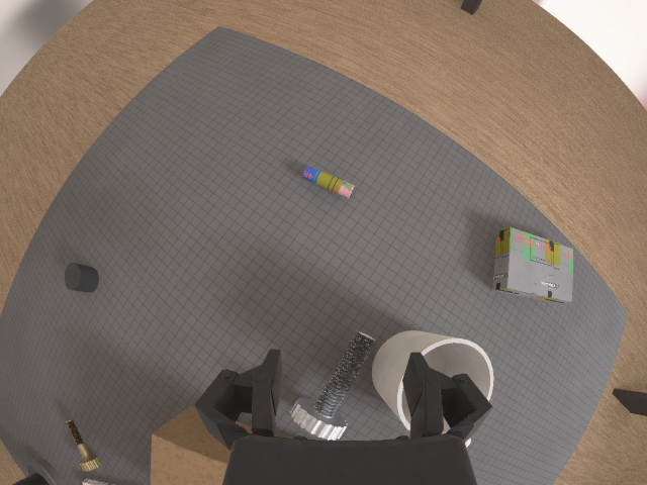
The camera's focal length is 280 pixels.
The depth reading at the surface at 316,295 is 0.253 m.
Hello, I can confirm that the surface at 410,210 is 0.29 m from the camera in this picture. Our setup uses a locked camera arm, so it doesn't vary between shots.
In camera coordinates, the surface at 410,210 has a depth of 0.29 m.
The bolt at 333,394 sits 0.215 m from the camera.
